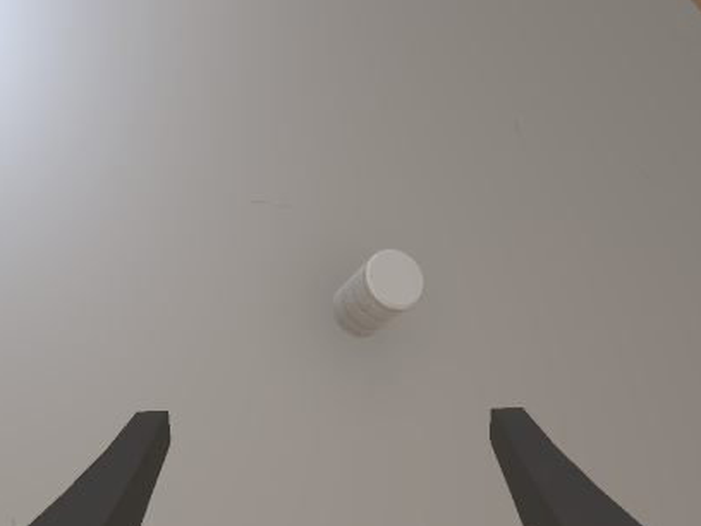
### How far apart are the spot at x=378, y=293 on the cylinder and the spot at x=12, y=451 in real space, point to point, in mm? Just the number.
127

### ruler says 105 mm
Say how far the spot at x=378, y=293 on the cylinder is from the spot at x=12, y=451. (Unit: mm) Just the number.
105

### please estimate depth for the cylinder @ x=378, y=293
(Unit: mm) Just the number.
178

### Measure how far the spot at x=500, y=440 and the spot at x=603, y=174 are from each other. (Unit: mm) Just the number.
222

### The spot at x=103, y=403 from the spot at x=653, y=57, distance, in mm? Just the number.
322

